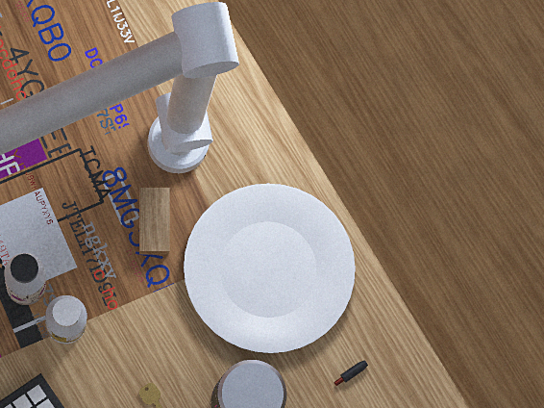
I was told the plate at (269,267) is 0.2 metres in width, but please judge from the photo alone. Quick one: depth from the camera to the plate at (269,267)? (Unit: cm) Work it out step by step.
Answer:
Physical size ≈ 19.0 cm
Edges: (209, 208), (329, 328)
Size in pixels = sqrt((329 - 209)^2 + (328 - 208)^2) = 170 px
Focal length ≈ 2170 px
Depth = focal length * physical size / size in pixels = 2170 * 19.0 / 170 = 242.5 cm
